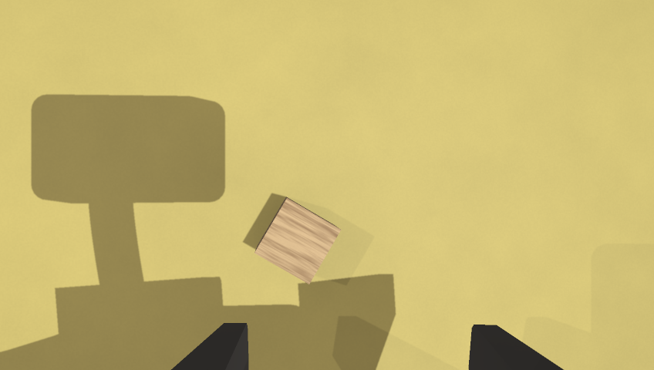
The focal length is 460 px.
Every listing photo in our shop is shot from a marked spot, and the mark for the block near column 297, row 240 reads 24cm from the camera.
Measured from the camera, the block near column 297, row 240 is 24cm away.
